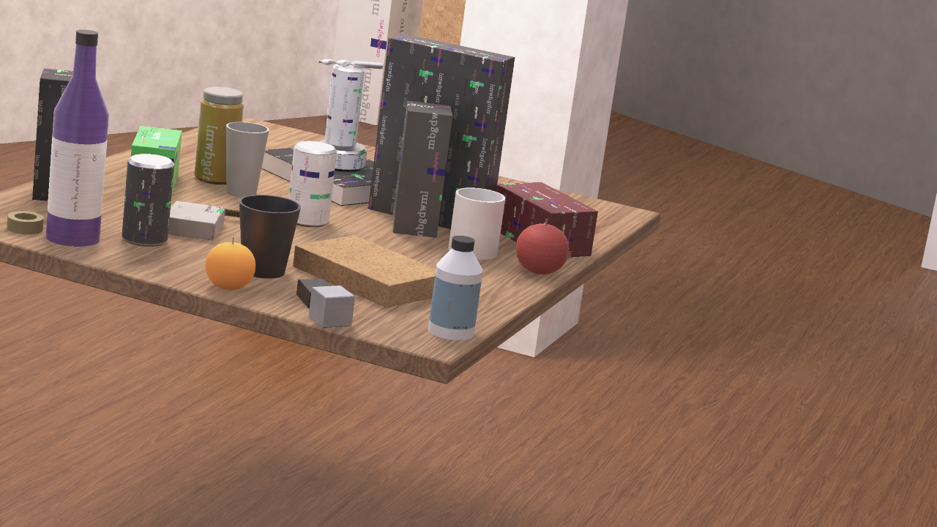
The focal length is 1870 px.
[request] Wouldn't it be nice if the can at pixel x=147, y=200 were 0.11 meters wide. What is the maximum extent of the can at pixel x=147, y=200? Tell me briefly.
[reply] 0.13 meters.
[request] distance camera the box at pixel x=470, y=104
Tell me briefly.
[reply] The camera is 2.91 meters from the box at pixel x=470, y=104.
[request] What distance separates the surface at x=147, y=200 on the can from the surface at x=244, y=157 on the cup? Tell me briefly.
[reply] About 0.33 meters apart.
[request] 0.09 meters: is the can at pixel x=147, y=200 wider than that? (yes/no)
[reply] No.
